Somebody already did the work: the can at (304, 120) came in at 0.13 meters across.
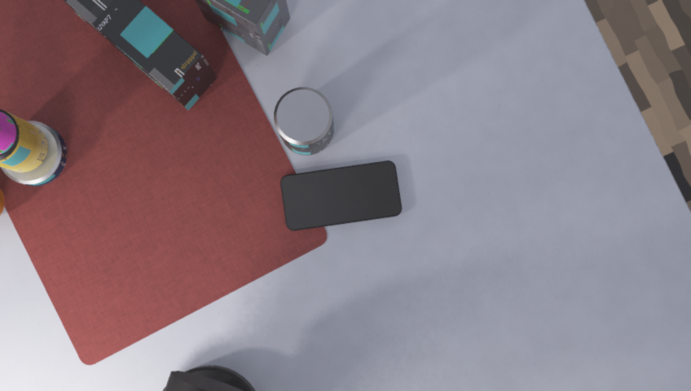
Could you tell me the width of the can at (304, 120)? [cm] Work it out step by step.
True size ≈ 13.0 cm (your figure)
There's nothing to calculate: the width is 13.0 cm.
